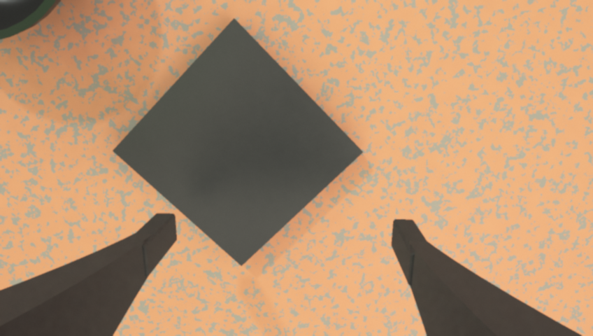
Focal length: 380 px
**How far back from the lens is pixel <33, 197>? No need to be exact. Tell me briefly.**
18 cm or so.

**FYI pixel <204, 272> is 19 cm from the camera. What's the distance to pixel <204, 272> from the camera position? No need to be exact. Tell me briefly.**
The answer is 19 cm.

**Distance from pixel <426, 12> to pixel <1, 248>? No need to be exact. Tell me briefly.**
Straight line: 23 cm.

